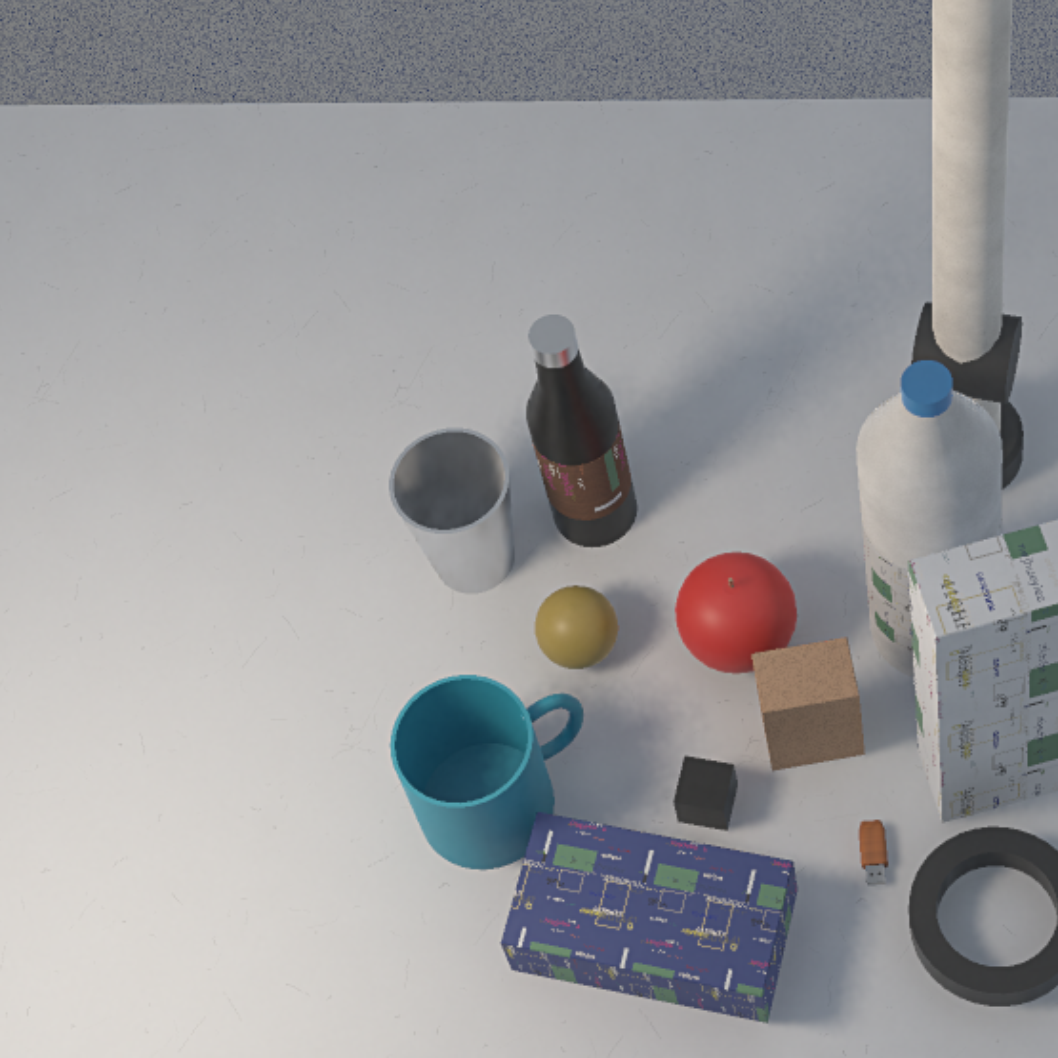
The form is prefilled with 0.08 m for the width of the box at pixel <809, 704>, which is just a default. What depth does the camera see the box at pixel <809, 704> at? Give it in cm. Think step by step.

Real size ≈ 6.3 cm
Edge pixels: (761, 712), (858, 695)
Apparent size = √((858 − 761)² + (712 − 695)²) = 98 px
Focal length ≈ 2780 px
Depth = focal length × real size ÷ apparent size = 2780 × 6.3 ÷ 98 = 178.7 cm
